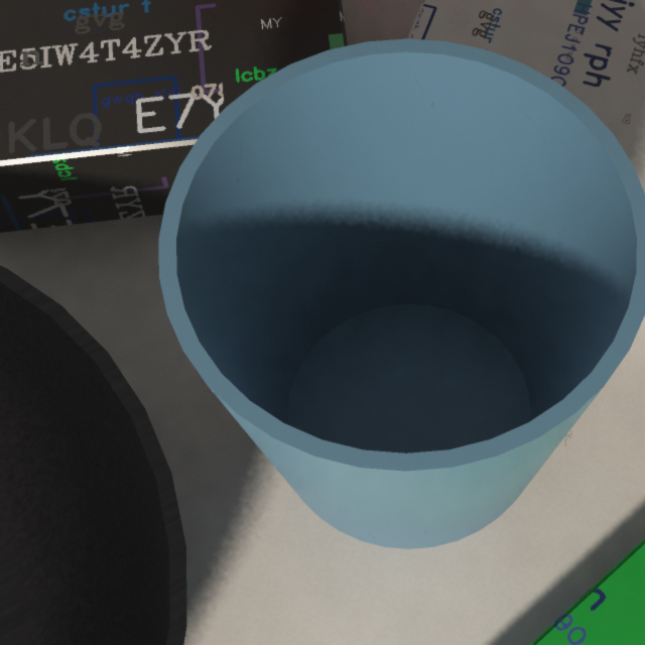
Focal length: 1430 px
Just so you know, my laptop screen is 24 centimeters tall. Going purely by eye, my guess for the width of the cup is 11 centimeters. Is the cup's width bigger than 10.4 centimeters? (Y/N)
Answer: N
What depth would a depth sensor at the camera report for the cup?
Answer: 31.5 centimeters
